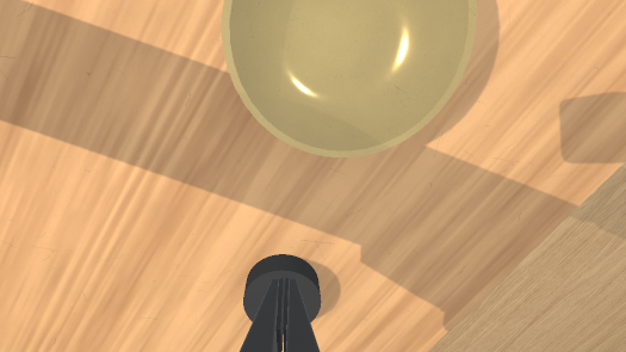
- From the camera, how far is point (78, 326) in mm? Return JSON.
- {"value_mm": 209}
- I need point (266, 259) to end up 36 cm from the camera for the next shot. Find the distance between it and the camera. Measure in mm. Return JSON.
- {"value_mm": 198}
